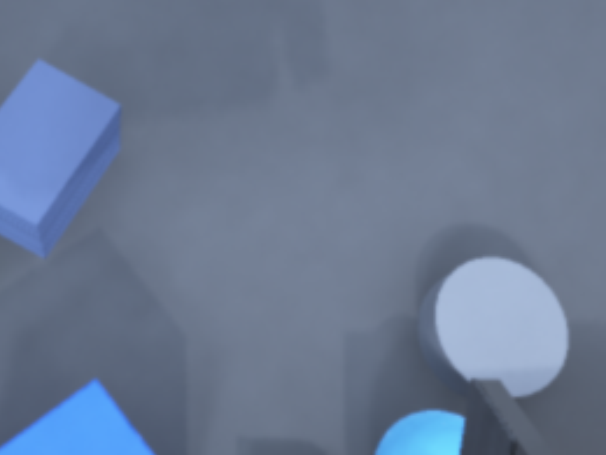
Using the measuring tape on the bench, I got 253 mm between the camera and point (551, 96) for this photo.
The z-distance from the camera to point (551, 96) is 253 mm.
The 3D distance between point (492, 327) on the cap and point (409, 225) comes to 41 mm.
